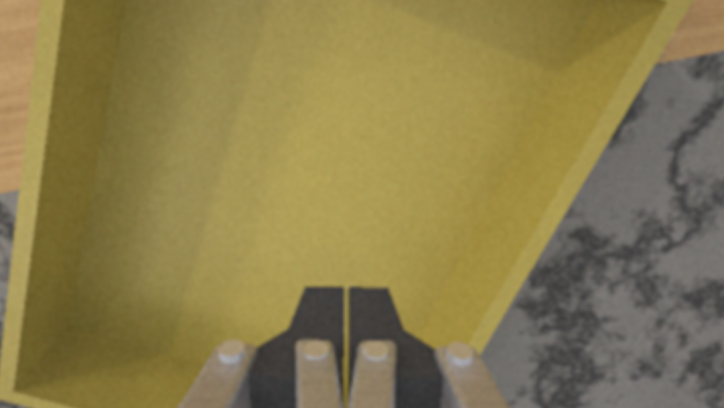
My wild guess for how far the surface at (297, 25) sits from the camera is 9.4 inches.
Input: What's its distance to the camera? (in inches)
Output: About 8 inches.
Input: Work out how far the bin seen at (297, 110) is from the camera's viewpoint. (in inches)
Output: 8.6 inches from the camera.
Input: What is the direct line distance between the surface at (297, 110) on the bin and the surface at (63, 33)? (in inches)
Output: It comes to 3.6 inches.
